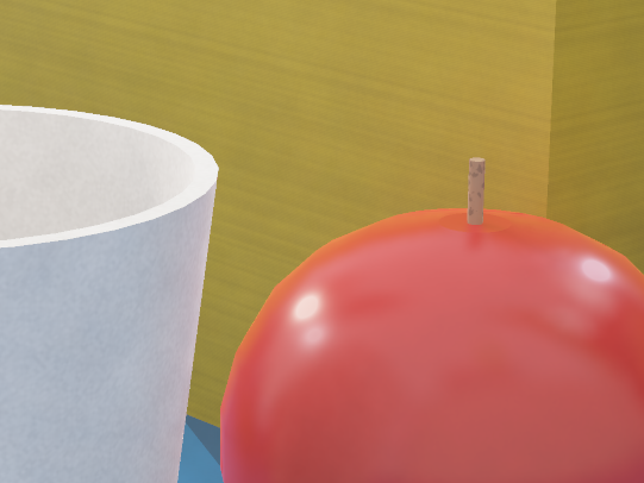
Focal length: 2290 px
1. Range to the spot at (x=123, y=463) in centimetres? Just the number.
29.6
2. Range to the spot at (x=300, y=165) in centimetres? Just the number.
44.2
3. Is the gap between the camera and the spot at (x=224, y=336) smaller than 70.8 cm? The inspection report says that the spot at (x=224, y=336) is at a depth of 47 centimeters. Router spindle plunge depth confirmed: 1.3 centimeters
Yes.
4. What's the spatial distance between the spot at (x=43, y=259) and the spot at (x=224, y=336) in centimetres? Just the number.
19.4
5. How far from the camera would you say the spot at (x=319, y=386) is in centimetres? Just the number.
34
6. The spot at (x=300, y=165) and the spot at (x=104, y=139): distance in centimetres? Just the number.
11.1
